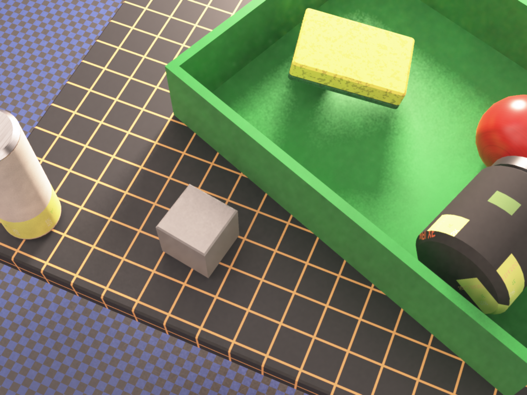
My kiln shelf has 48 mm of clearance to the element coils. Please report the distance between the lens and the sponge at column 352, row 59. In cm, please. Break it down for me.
Real size ≈ 10.9 cm
Edge pixels: (296, 43), (408, 75)
Size in the image = sqrt((408 - 296)^2 + (75 - 43)^2) = 116 px
Focal length ≈ 700 px
Depth = focal length * real size / size in the image = 700 * 10.9 / 116 = 65.8 cm
